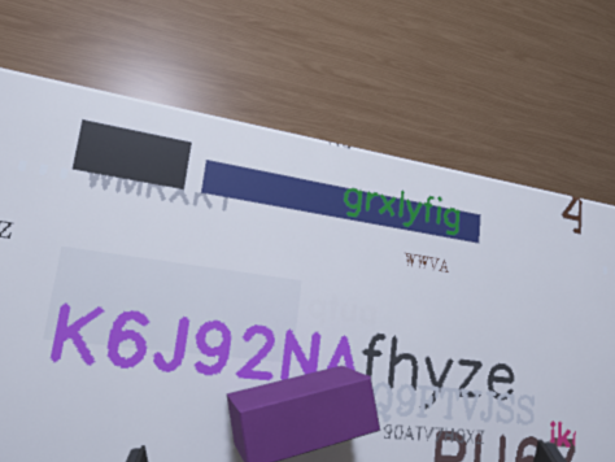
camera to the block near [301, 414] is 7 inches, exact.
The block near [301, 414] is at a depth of 7 inches.
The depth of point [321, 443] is 7 inches.
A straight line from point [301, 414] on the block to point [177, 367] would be 2 inches long.
